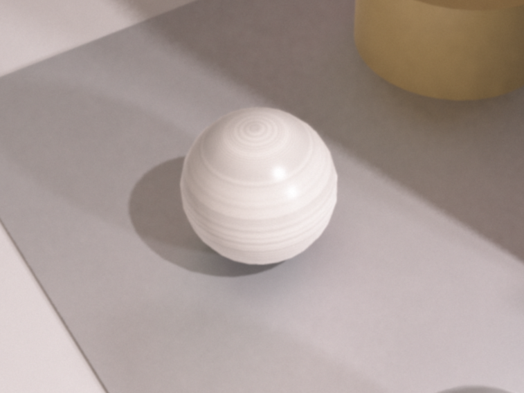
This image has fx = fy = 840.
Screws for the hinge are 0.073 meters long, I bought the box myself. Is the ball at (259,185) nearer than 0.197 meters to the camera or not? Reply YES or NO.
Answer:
NO
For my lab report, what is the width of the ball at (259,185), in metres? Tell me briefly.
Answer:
Approximately 0.054 meters.
